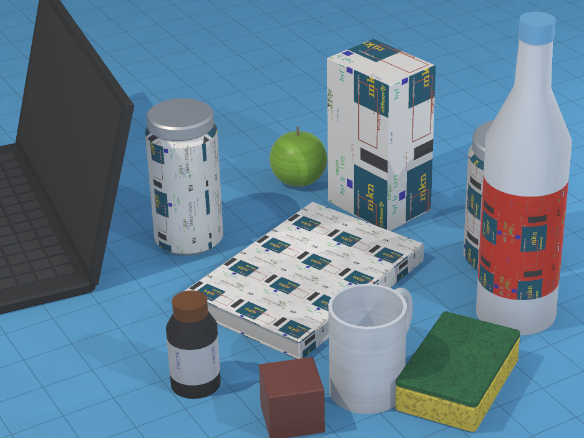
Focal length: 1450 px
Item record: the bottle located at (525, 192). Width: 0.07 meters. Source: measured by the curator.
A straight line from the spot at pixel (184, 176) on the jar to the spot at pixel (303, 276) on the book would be 0.14 meters long.
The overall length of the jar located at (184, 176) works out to 0.15 meters.
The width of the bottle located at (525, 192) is 0.07 meters.
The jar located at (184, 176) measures 0.06 meters across.
